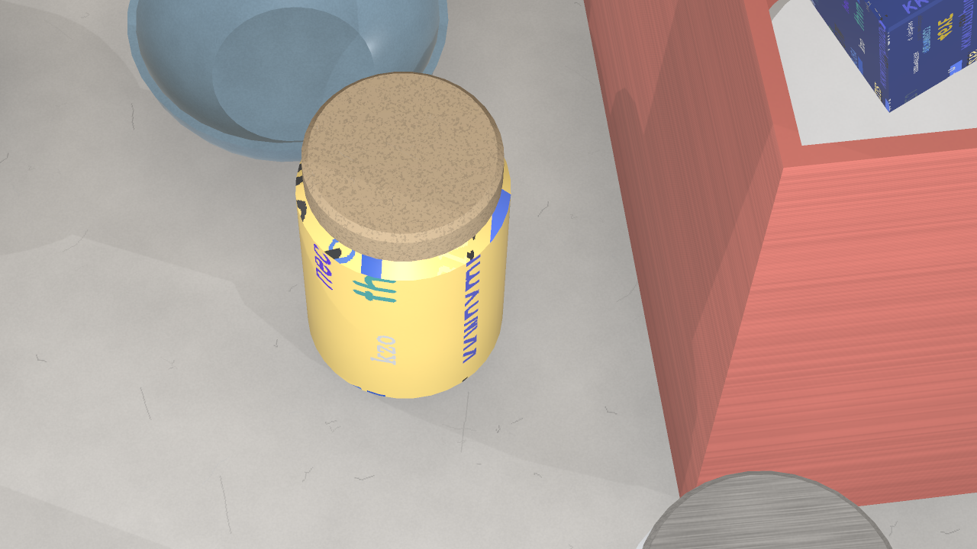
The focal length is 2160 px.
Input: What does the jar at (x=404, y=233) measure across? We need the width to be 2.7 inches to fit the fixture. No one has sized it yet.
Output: about 2.5 inches
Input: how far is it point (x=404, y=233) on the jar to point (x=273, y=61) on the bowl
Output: about 6.9 inches
